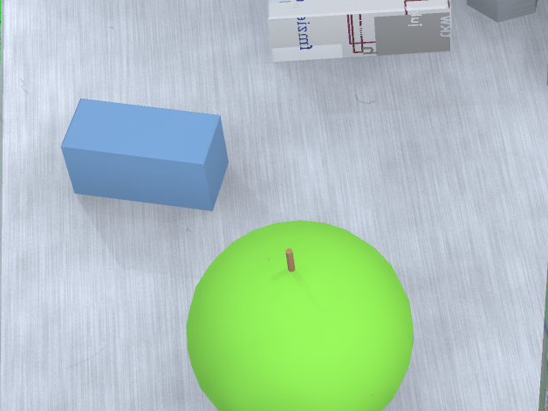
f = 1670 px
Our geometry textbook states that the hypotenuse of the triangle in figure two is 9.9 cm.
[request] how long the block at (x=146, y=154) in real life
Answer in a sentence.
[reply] It comes to about 6.9 cm.
